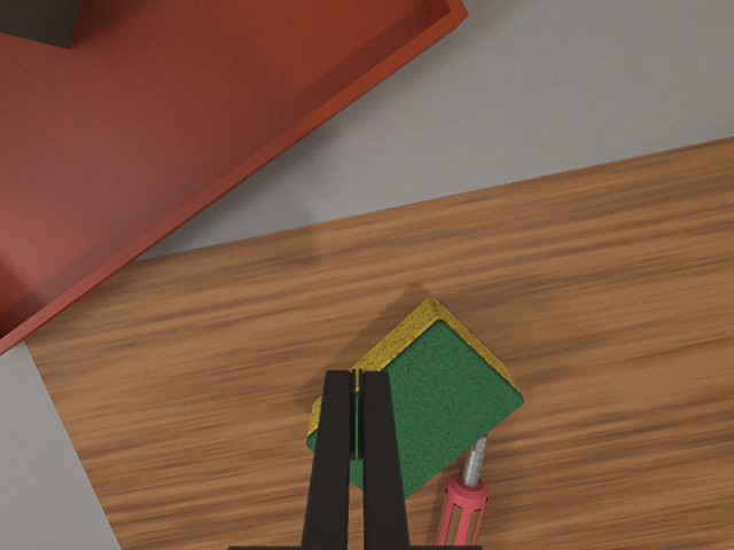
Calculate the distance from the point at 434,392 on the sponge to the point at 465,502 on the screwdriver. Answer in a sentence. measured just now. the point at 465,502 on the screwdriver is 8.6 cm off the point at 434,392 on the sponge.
I'll go with the given 8.6 cm.
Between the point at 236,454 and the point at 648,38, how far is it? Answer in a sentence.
I get 31.2 cm.
